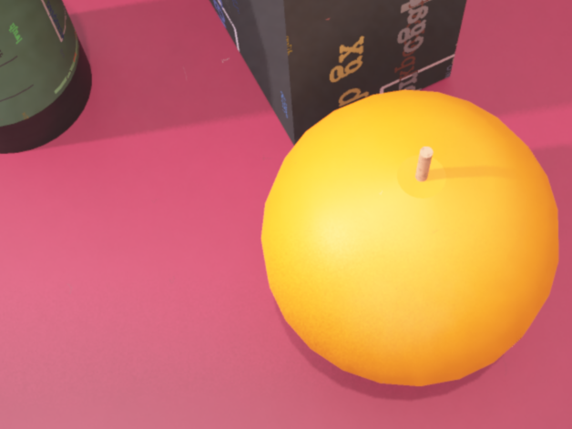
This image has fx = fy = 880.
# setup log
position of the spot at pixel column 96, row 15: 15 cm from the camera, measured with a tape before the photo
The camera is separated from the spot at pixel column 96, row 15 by 15 cm.
